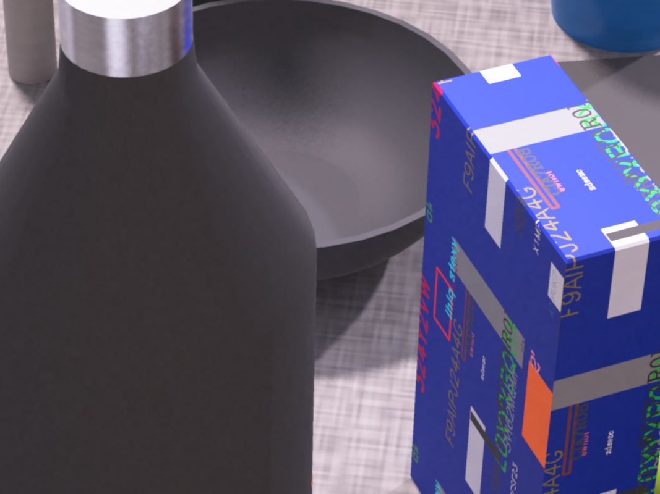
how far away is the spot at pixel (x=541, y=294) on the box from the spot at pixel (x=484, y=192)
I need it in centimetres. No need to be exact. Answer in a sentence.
I get 4cm.
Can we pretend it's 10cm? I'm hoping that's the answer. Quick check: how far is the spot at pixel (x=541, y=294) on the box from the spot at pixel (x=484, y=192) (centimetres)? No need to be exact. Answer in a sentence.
I get 4cm.
